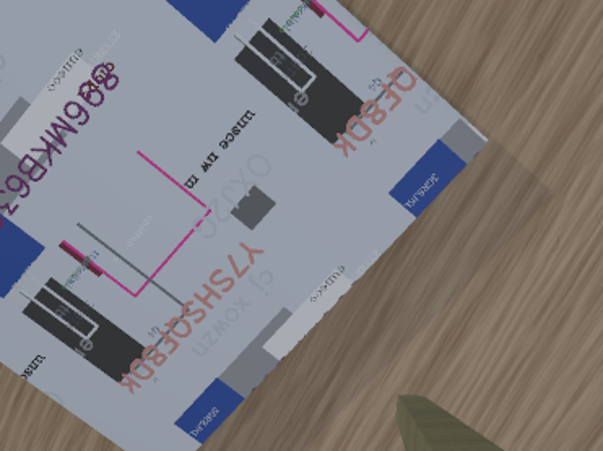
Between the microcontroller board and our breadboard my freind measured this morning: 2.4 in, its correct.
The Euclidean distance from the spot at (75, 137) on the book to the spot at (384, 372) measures 5.1 in.
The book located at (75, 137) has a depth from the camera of 7.6 in.
